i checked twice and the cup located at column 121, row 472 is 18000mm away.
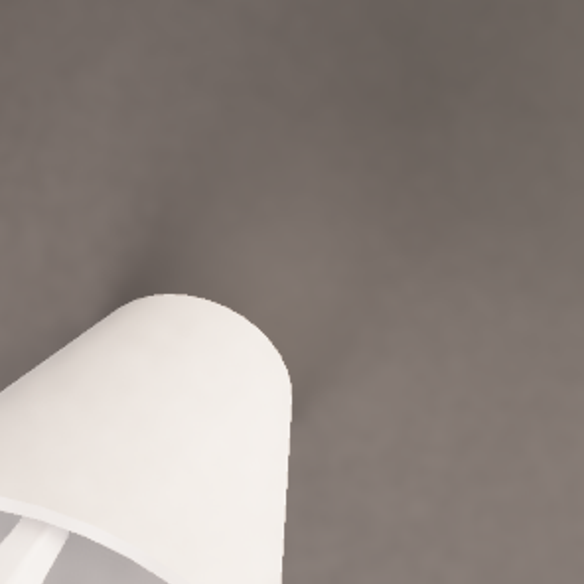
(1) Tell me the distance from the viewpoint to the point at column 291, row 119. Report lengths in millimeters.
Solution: About 141mm
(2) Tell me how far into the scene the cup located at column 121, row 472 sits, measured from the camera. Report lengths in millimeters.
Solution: I think there's been a mix-up: it looks like 104mm, not 18000mm.
